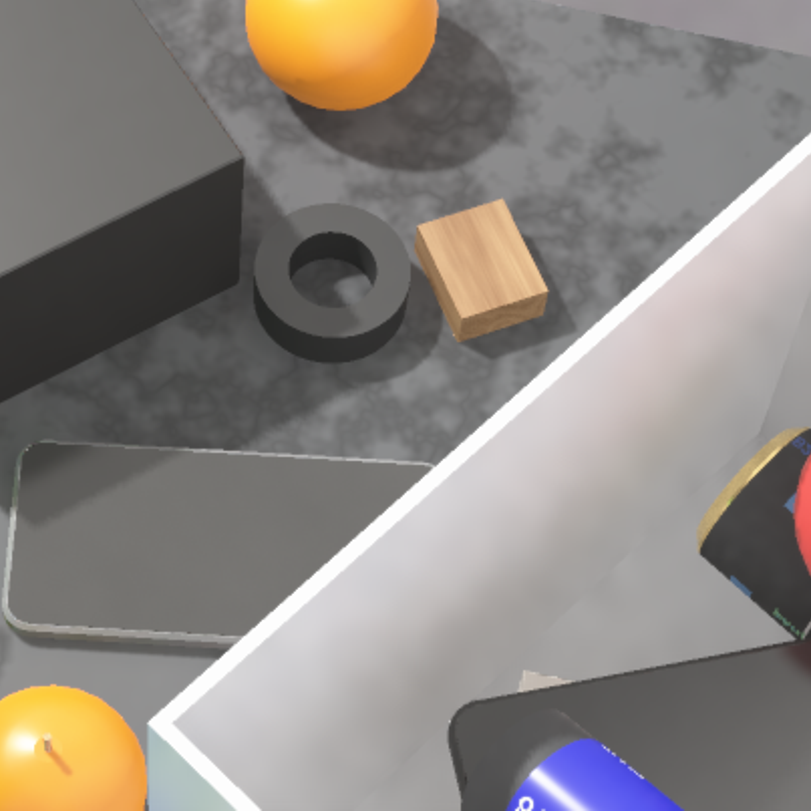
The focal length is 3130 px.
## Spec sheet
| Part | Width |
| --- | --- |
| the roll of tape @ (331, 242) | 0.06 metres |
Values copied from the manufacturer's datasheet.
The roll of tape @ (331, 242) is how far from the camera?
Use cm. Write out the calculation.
True size ≈ 6.0 cm (your figure)
Edges: (254, 283), (409, 283)
Size in pixels = 409 - 254 = 155 px
Depth = focal length * true size / size in pixels = 3130 * 6.0 / 155 = 121.2 cm
